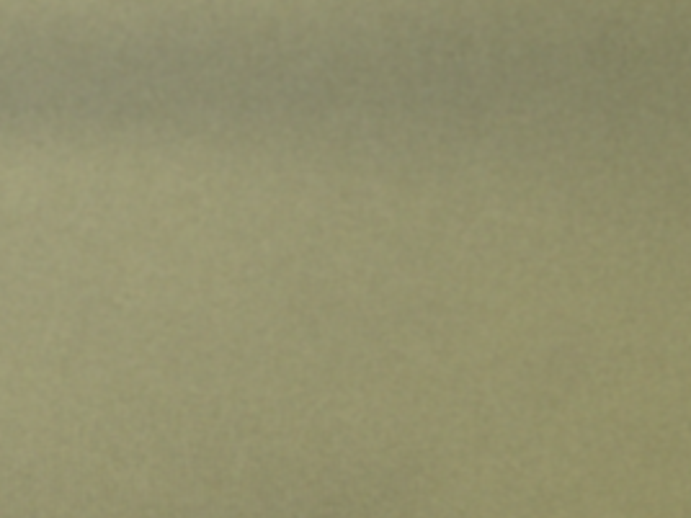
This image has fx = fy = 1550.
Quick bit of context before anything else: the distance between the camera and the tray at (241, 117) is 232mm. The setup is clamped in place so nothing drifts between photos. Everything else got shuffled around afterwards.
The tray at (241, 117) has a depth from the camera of 232mm.
